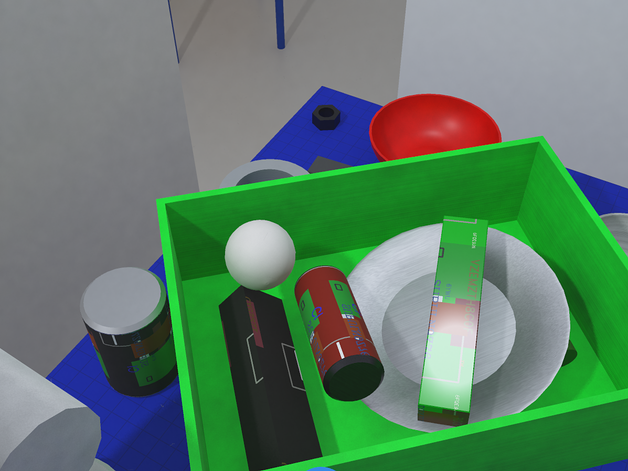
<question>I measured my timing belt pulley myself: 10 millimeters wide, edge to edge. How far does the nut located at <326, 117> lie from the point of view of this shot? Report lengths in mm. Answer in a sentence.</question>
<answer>It's 949 millimeters away.</answer>
